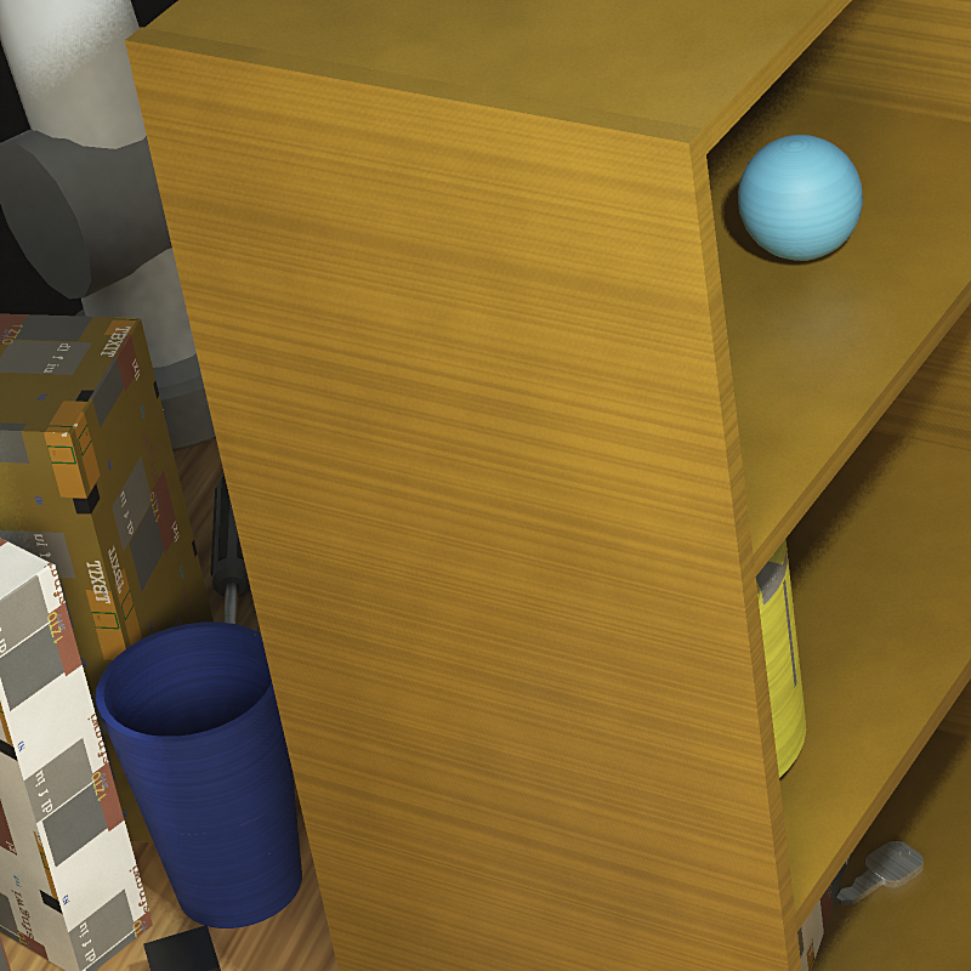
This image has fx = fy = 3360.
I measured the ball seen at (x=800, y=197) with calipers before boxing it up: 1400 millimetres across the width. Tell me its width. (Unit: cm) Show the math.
1400 millimetres can't be right, so I'll go by the picture.
Distance from the camera ≈ 105.9 cm
Opposite edges: (744, 225), (855, 170)
Span in pixels = √((855 − 744)² + (225 − 170)²) = 124 px
Real span = distance from the camera × span in pixels / focal length = 105.9 × 124 / 3360 = 3.9 cm
